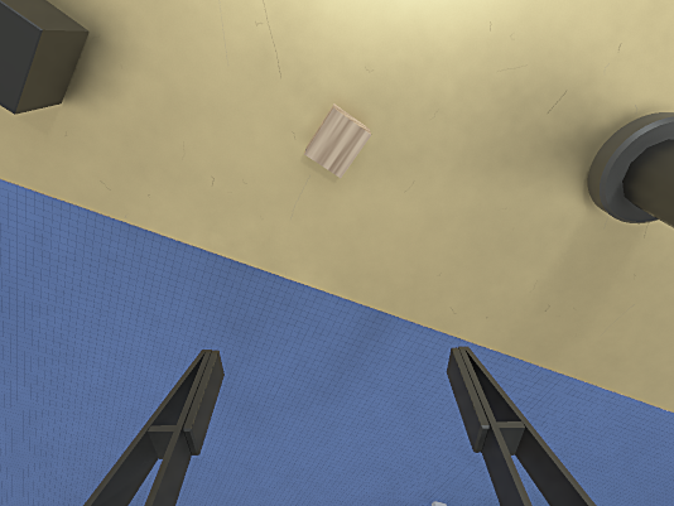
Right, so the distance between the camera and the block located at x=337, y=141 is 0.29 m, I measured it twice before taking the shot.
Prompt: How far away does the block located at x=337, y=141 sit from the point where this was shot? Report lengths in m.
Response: I'll go with the given 0.29 m.

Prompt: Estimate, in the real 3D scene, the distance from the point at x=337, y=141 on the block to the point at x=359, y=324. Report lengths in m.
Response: It comes to 1.12 m.

